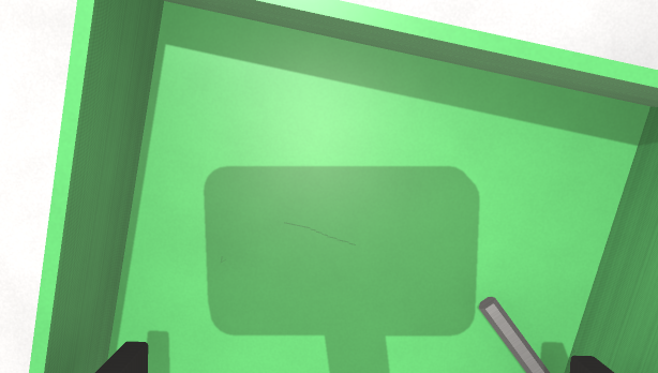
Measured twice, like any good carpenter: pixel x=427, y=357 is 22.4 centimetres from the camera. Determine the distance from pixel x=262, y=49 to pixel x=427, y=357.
13.8 centimetres
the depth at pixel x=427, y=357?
22.4 centimetres
